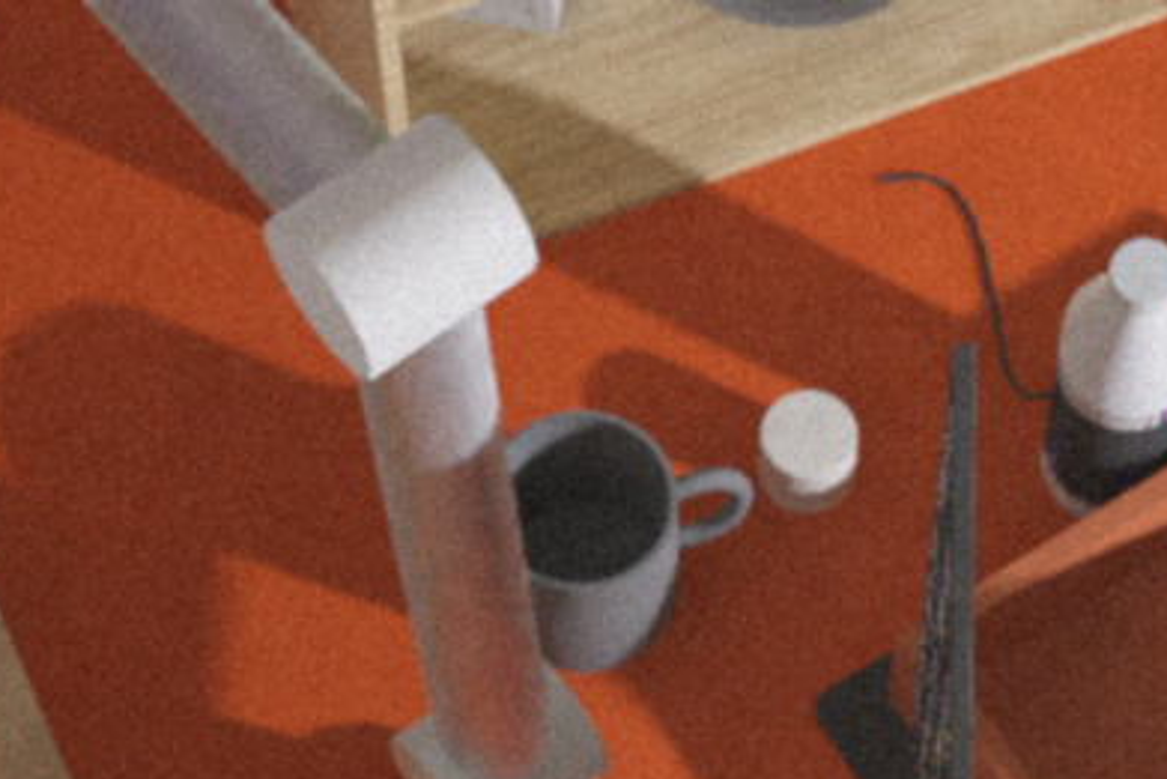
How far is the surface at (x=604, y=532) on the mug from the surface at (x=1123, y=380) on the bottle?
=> Roughly 0.9ft
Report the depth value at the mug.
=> Roughly 7.4ft
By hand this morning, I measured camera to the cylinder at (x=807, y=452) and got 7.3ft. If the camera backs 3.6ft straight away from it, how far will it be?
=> 10.9ft
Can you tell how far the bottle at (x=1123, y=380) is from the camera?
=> Roughly 6.9ft
